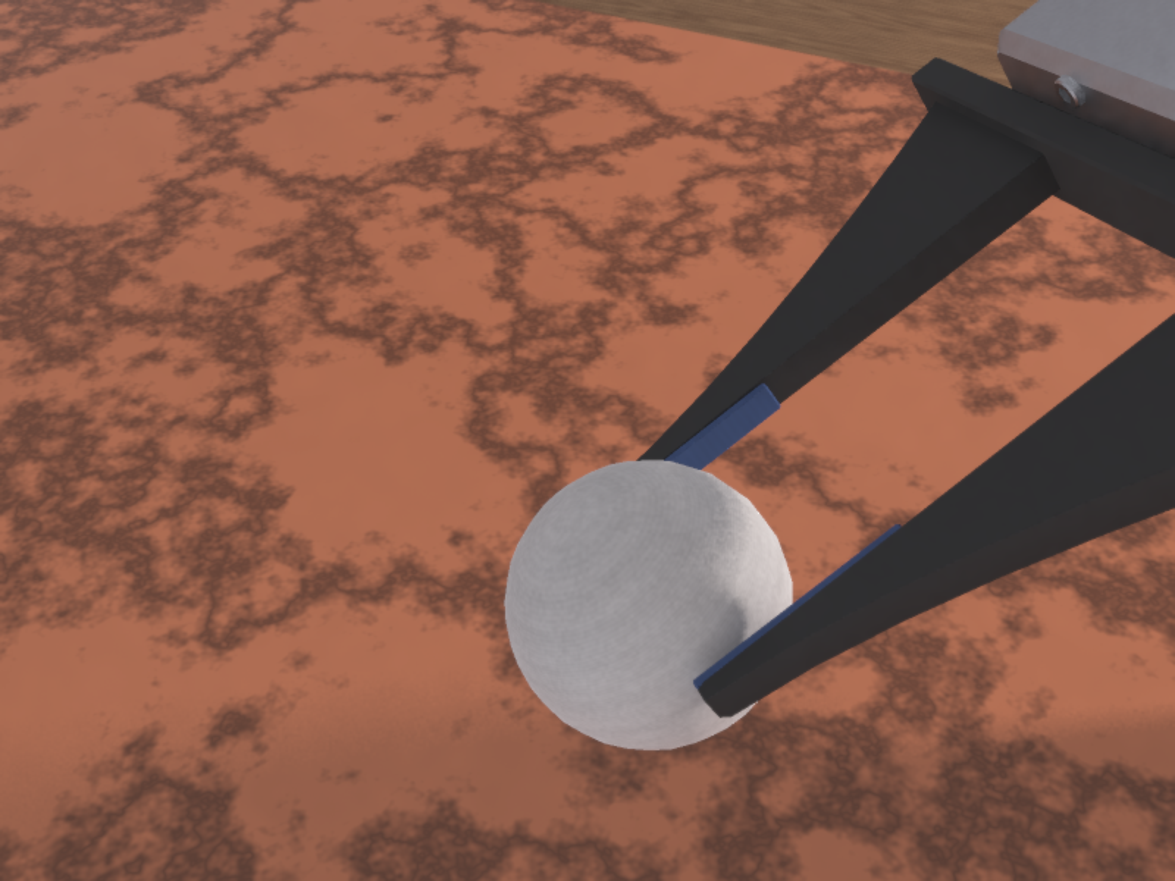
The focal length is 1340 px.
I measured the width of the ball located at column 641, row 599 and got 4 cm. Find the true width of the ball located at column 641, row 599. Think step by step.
True span ≈ 4.0 cm (your figure)
So the width is 4.0 cm.
